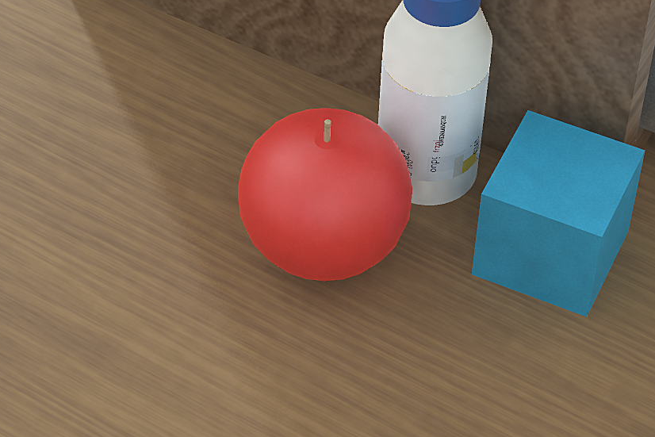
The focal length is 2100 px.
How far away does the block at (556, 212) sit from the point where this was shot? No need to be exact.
I'd estimate 32 in.
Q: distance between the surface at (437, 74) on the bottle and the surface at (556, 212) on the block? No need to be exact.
I'd say 3 in.
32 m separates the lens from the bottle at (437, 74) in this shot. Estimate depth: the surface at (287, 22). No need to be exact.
About 36 in.
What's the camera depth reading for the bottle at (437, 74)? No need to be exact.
I think there's been a mix-up: it looks like 32 in, not 32 m.
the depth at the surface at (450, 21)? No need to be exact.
It's roughly 32 in from the lens.
